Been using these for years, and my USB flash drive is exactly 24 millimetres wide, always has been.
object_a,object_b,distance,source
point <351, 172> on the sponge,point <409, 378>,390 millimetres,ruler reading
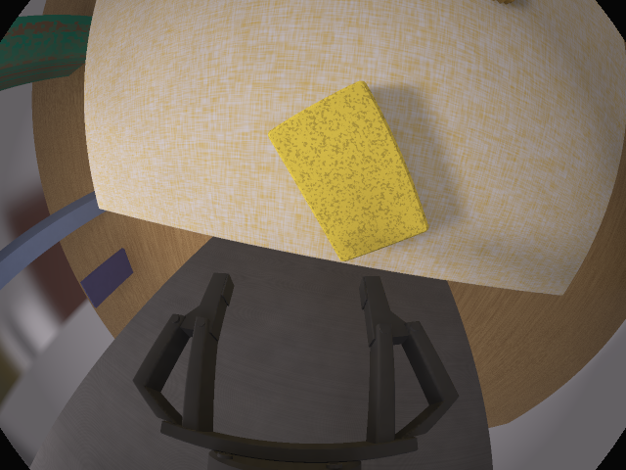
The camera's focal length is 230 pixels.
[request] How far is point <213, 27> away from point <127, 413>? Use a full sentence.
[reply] Point <213, 27> and point <127, 413> are 518 millimetres apart.
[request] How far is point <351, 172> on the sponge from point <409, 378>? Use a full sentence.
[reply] Measured point to point, point <351, 172> on the sponge and point <409, 378> are 390 millimetres apart.
